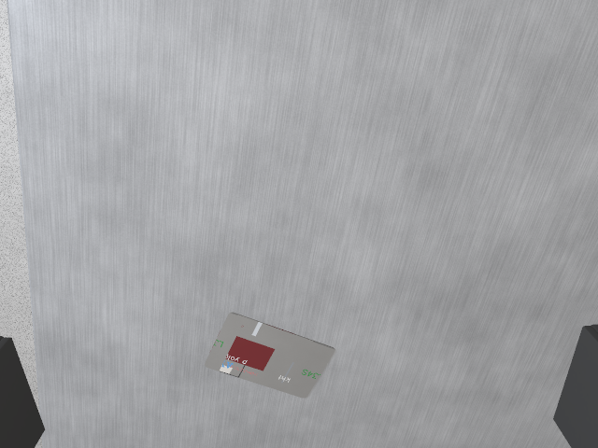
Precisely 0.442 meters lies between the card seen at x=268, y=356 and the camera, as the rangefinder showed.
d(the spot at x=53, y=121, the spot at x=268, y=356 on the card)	0.277 meters
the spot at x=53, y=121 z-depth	0.344 meters
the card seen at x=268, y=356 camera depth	0.442 meters
